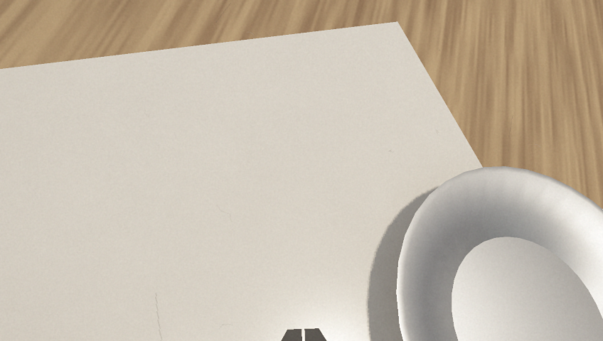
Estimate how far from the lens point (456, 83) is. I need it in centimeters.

26.6 centimeters

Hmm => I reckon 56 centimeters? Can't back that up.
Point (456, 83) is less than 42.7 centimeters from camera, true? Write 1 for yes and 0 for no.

1

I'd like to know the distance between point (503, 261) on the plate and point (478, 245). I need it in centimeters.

1.4 centimeters

